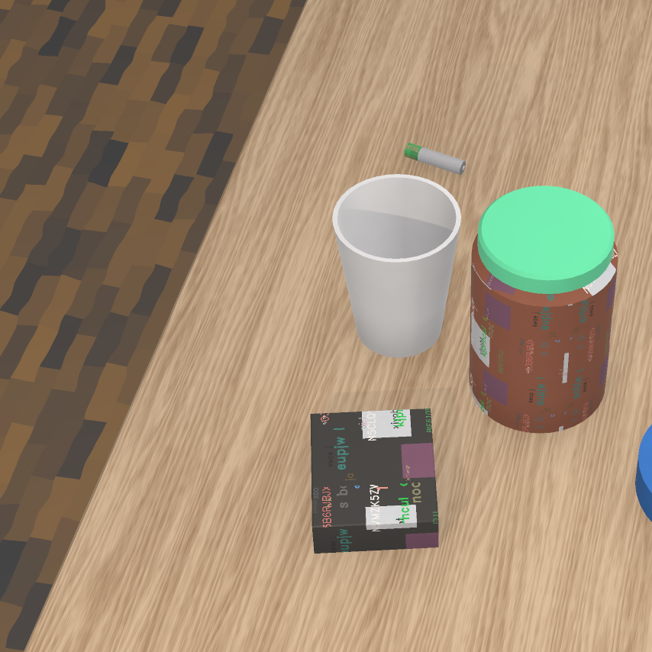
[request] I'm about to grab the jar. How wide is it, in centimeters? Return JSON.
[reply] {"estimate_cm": 8.4}
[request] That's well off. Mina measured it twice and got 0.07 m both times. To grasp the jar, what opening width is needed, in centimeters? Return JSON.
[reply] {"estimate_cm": 7}
